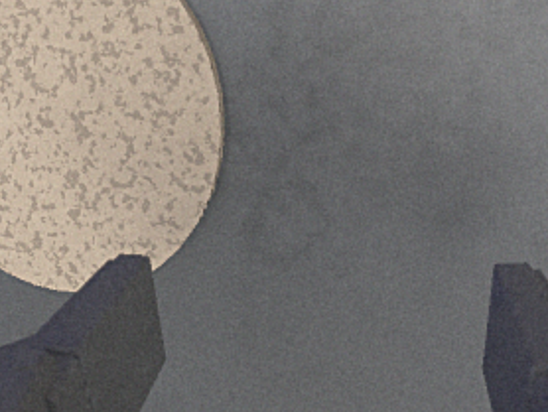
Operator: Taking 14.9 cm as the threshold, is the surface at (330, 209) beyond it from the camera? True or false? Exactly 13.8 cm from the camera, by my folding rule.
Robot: False
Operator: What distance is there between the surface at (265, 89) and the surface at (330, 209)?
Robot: 3 cm
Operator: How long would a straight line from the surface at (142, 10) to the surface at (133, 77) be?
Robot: I get 1.5 cm.
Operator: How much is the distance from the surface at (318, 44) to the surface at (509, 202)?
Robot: It comes to 5.4 cm.
